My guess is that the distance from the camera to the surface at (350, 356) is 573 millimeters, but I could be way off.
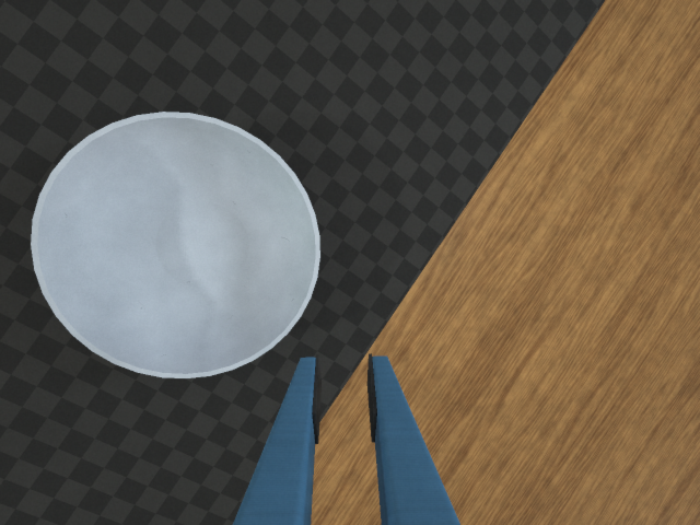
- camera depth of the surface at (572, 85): 1355 millimeters
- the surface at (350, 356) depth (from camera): 284 millimeters
